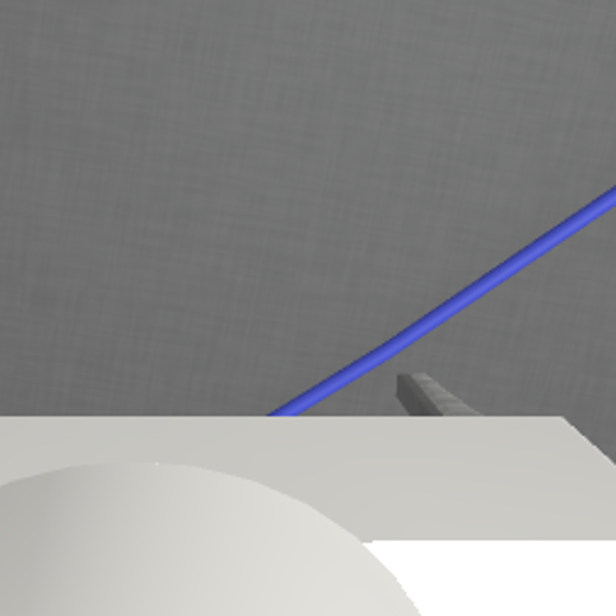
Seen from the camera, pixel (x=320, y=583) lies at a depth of 6.2 centimetres.
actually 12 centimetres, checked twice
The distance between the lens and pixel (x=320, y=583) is 12 centimetres.
